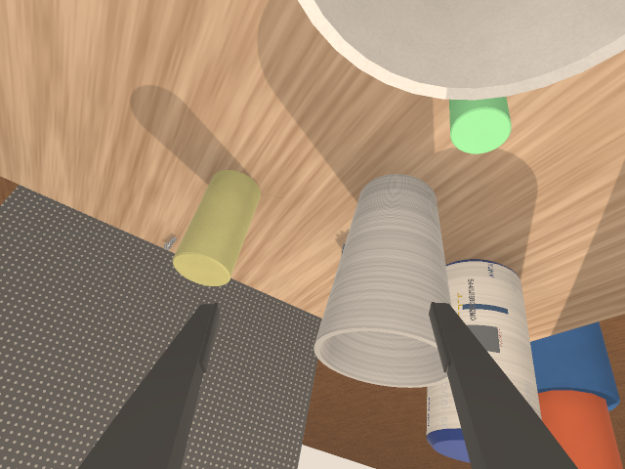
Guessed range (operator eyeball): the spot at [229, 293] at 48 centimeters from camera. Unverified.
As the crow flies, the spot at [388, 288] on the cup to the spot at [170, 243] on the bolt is 22 centimeters.
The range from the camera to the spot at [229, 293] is 73 centimeters.
